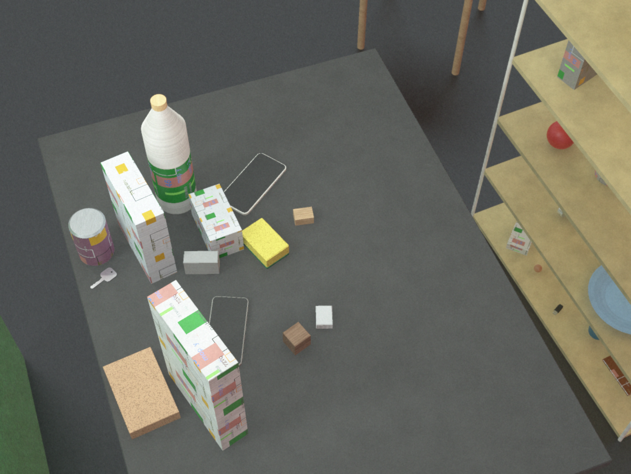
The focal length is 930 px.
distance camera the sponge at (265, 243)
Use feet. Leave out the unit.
6.3

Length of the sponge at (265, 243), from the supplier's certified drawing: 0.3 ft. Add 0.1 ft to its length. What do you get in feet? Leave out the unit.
0.4

